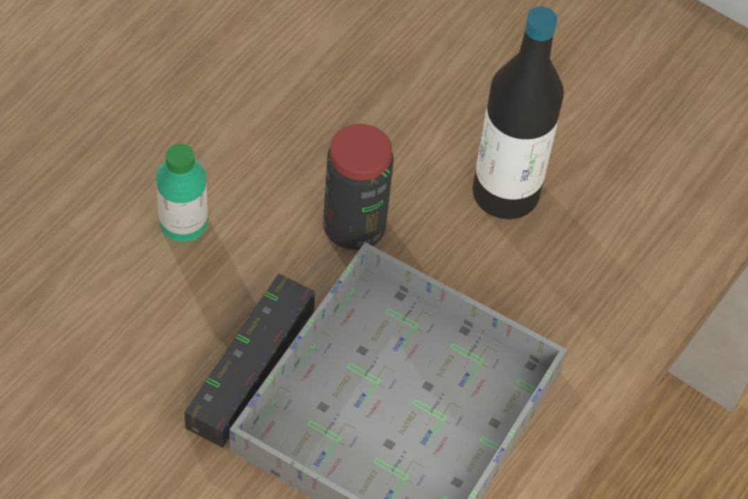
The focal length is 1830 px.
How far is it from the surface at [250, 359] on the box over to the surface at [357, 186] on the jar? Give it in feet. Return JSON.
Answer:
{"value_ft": 0.7}
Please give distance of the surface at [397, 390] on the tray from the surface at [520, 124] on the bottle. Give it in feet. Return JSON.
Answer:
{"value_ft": 1}
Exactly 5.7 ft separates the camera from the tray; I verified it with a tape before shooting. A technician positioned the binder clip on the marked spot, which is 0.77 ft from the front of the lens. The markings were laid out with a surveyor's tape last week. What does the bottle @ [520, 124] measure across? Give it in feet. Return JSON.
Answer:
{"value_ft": 0.2}
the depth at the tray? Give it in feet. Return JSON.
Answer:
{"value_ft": 5.7}
